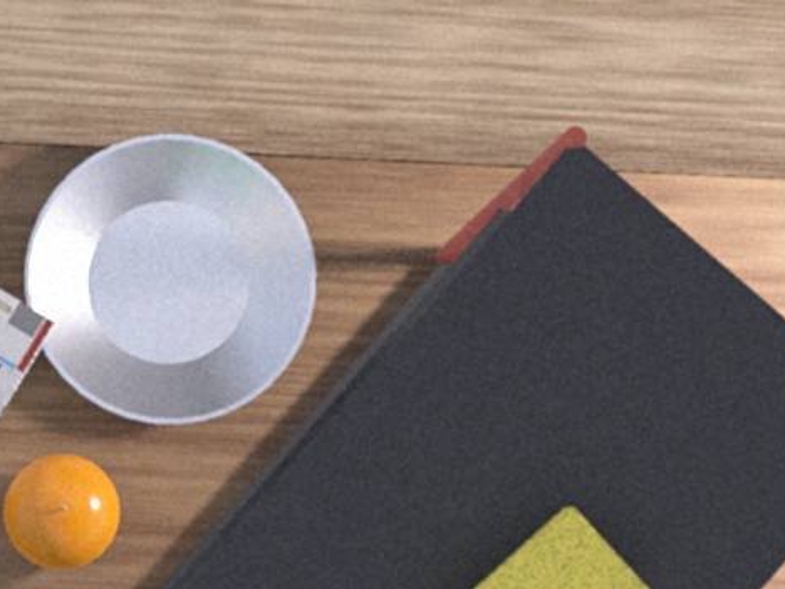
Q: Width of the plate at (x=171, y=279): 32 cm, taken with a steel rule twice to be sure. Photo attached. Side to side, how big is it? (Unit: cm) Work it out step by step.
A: True size ≈ 32.0 cm (as stated)
There's nothing to calculate: the width is 32.0 cm.
